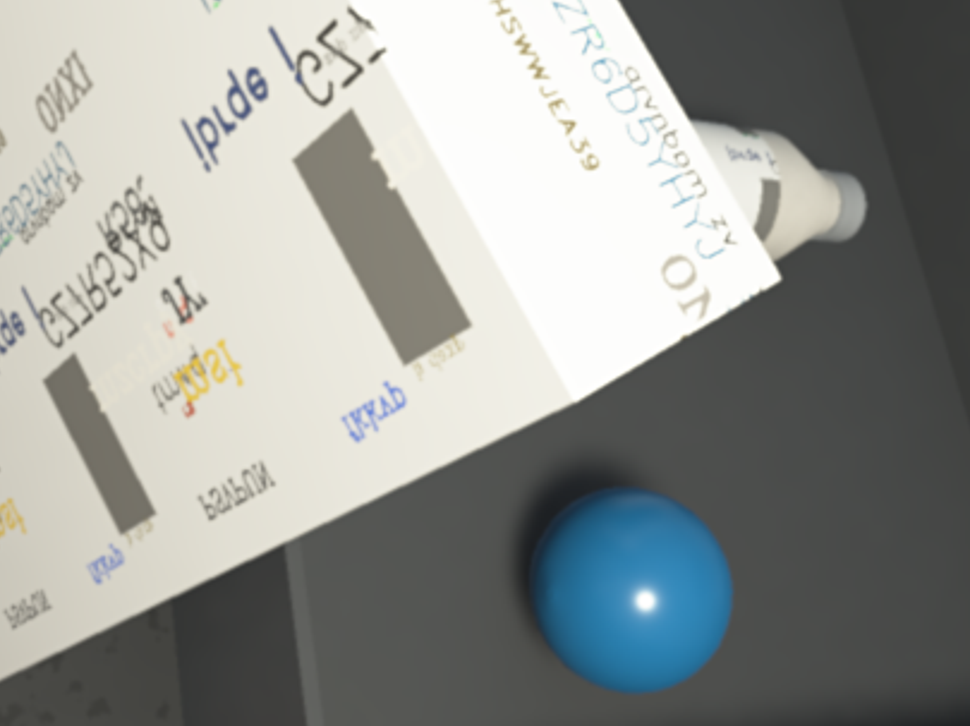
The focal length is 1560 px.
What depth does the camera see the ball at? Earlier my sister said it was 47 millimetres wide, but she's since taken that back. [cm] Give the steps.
Physical size ≈ 6.4 cm
Edges: (530, 589), (731, 589)
Apparent size = 731 - 530 = 201 px
Depth = focal length × physical size / apparent size = 1560 × 6.4 / 201 = 49.7 cm
